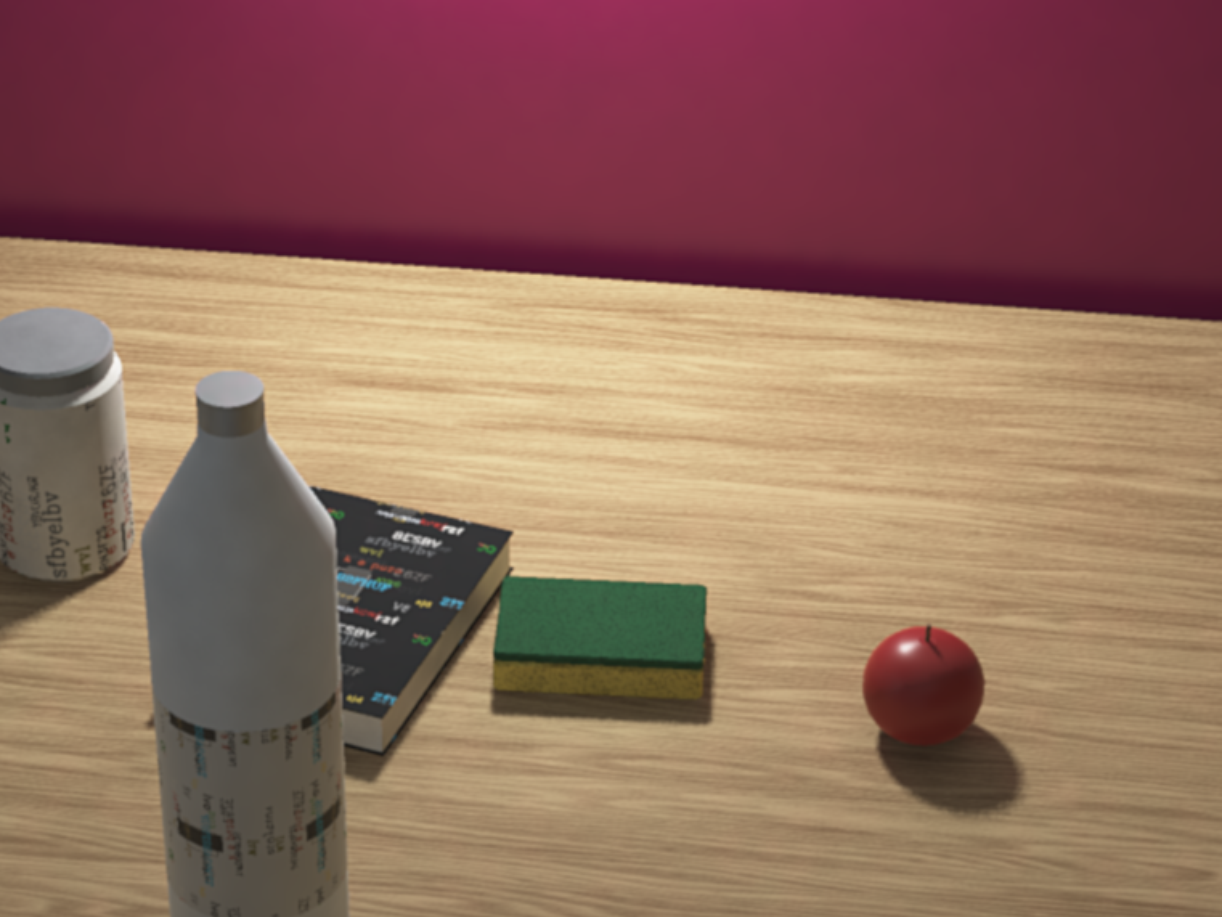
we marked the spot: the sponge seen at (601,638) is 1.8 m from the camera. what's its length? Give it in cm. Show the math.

Distance ~ 180.0 cm, as given
Edge pixels: (497, 632), (704, 642)
Span in the image = sqrt((704 - 497)**2 + (642 - 632)**2) = 207 px
Focal length ~ 3320 px
True span = distance * span in the image / focal length = 180.0 * 207 / 3320 = 11.2 cm
